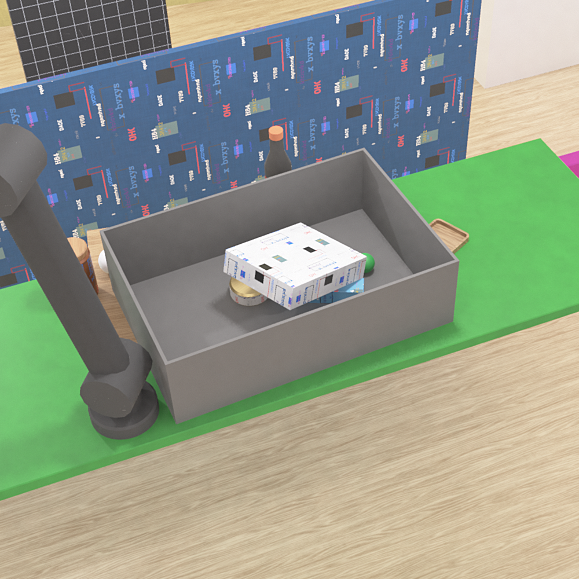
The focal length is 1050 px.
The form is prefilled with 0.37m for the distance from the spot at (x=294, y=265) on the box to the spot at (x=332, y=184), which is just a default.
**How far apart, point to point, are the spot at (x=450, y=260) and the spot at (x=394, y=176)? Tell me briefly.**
Estimated: 0.97m.

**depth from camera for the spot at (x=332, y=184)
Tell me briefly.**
Estimated at 2.31m.

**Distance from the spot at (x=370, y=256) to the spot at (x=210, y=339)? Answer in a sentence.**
It's about 0.38m.

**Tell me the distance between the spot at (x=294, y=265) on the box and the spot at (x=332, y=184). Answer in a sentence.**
The distance is about 0.3m.

